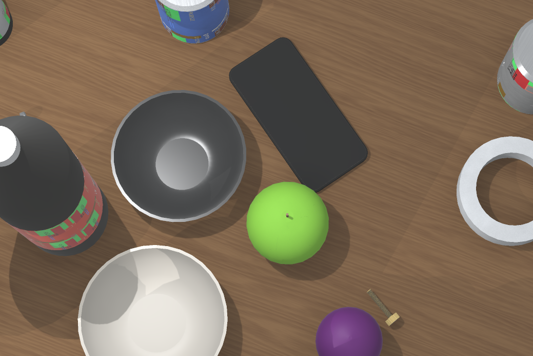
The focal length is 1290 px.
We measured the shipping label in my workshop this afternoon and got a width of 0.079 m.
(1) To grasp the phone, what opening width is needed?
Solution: Around 0.077 m.
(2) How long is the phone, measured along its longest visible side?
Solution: Around 0.16 m.
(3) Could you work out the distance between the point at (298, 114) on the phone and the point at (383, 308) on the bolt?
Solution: Around 0.22 m.
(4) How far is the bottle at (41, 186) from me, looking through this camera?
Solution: Around 1.078 m.
